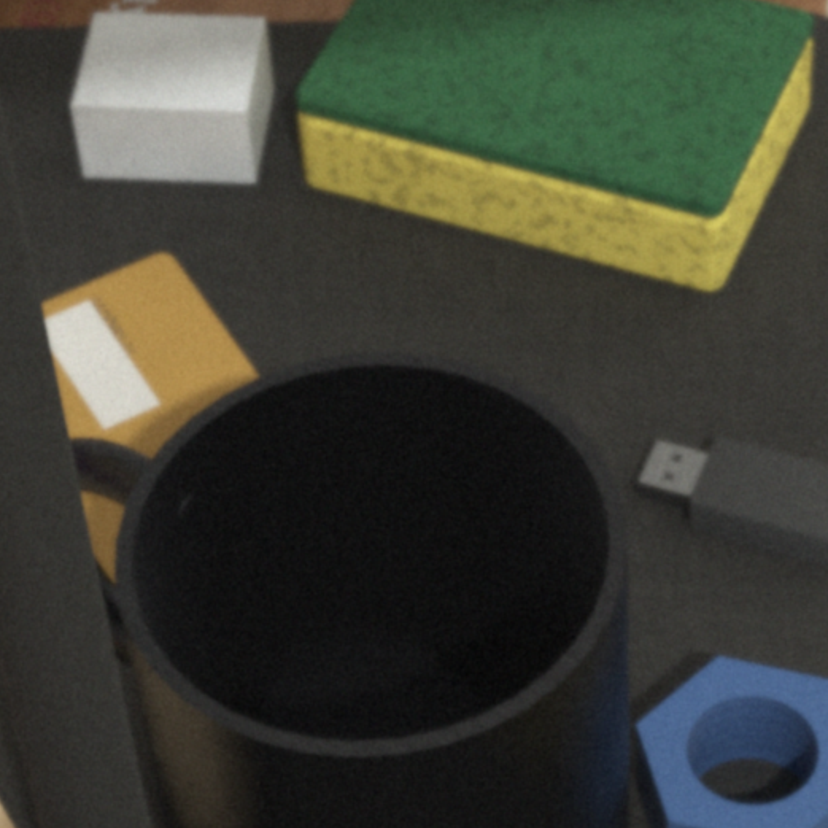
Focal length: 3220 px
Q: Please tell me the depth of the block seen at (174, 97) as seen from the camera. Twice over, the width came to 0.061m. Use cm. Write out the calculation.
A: Real size = 6.1 cm (from the question)
Edges: (75, 93), (271, 100)
Size in the image = √((271 - 75)² + (100 - 93)²) = 196 px
Depth = focal length · real size / size in the image = 3220 · 6.1 / 196 = 100.2 cm
